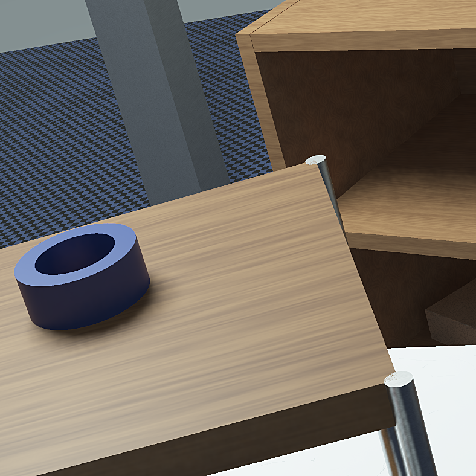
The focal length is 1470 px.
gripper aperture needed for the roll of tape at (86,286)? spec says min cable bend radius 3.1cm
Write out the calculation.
Depth: about 55.1 cm
Edges: (22, 296), (142, 256)
Apparent span = sqrt((142 - 22)^2 + (296 - 256)^2) = 126 px
Actual span = depth * apparent span / focal length = 55.1 * 126 / 1470 = 4.7 cm
